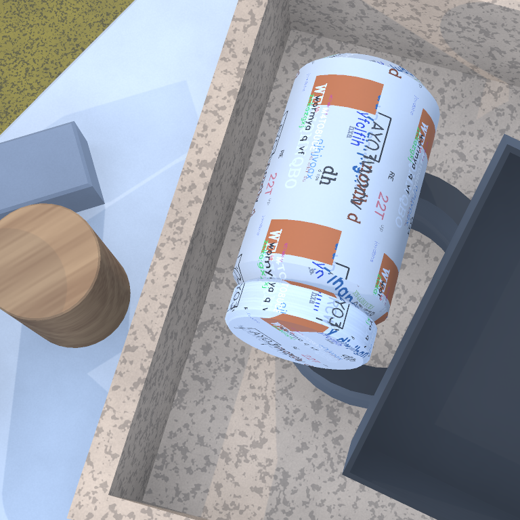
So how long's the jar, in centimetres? 12.1
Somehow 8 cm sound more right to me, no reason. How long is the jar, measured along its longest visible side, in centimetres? 12.1
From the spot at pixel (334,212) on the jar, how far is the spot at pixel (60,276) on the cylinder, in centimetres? 12.2
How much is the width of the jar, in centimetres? 5.9
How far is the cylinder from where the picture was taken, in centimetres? 42.8
